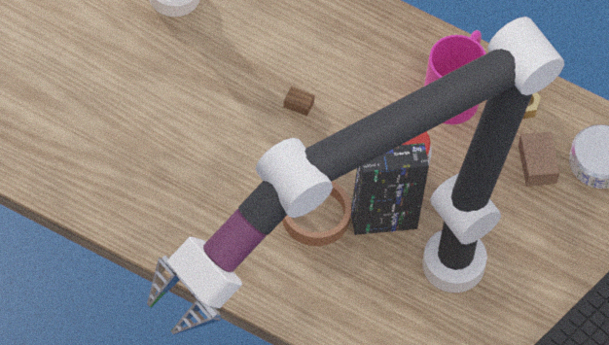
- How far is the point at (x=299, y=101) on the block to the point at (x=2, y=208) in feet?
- 3.7 ft
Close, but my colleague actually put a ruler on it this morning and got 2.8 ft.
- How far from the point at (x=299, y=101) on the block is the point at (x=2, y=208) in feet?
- 2.8 ft
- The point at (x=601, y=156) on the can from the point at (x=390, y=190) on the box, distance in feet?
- 0.8 ft
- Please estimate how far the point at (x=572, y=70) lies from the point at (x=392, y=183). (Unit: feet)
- 3.6 ft
